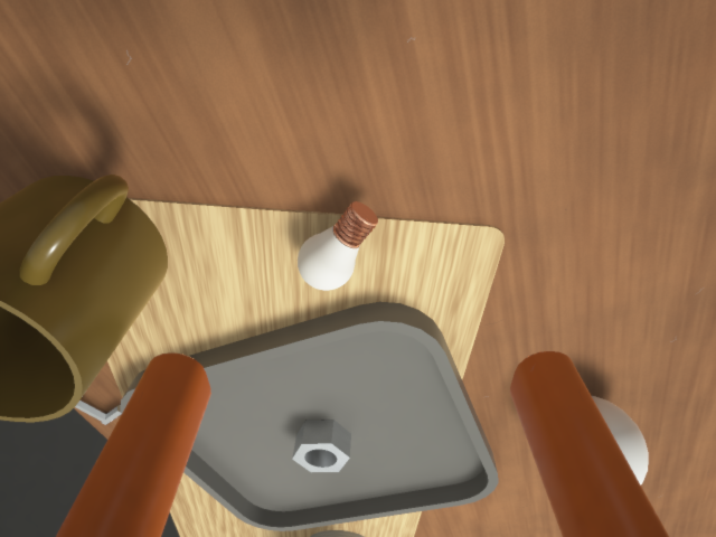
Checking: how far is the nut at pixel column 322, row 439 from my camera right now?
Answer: 312 millimetres
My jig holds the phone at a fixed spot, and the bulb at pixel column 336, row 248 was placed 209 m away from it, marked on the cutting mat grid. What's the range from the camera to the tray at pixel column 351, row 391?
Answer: 305 millimetres
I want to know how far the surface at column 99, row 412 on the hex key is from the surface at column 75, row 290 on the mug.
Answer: 205 millimetres
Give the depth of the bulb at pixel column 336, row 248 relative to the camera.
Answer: 209 m can't be right. It looks like about 209 millimetres.
